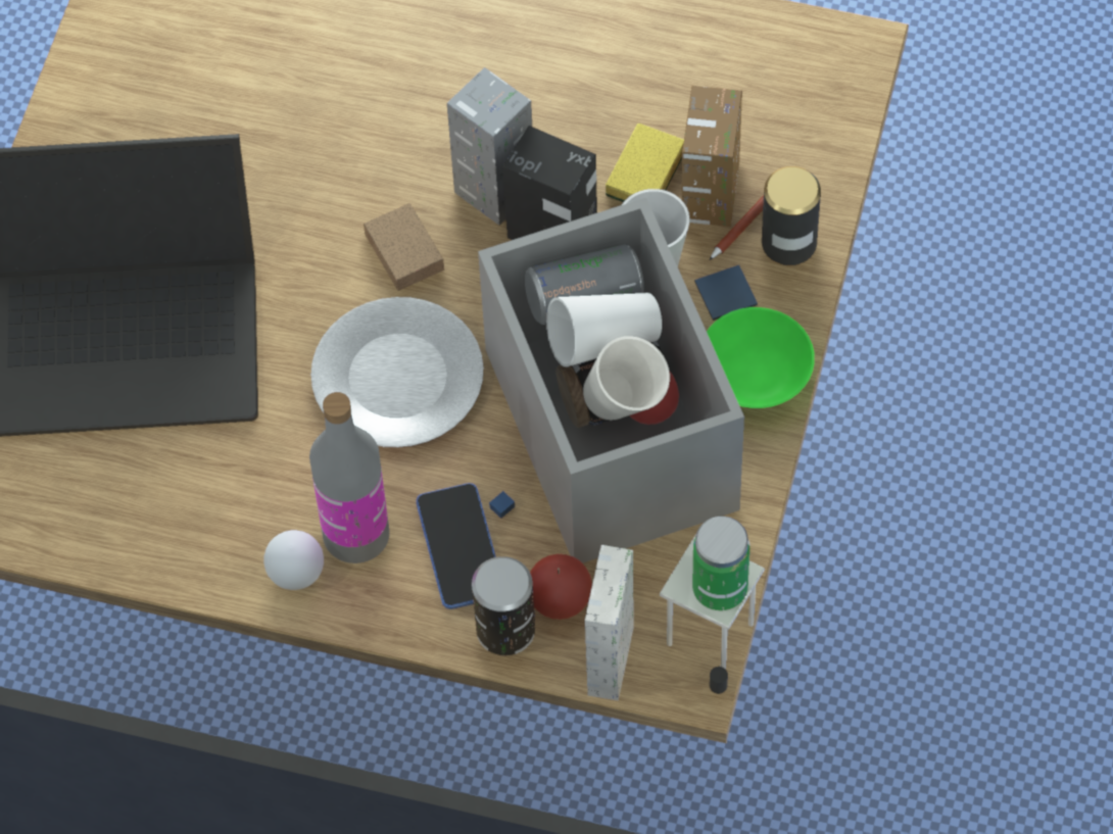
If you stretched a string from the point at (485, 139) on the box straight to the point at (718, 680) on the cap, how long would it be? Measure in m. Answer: ~0.68 m
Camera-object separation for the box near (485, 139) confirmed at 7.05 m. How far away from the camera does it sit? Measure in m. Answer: 7.05 m
